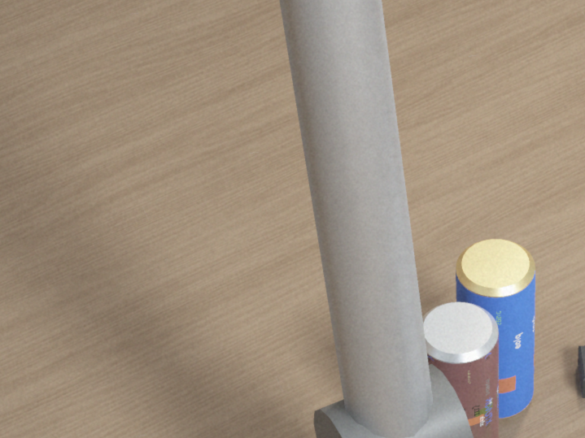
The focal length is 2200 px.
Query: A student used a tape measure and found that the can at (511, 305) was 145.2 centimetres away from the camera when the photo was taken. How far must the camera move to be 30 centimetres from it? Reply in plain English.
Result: That comes to 115.2 centimetres.
